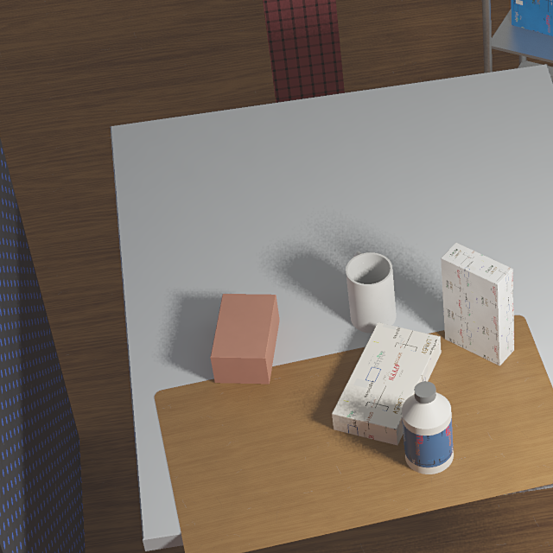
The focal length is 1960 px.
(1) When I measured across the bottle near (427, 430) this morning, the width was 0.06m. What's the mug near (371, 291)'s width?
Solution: about 0.06m
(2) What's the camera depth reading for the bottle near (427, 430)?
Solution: about 2.37m
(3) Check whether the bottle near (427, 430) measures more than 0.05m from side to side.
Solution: yes
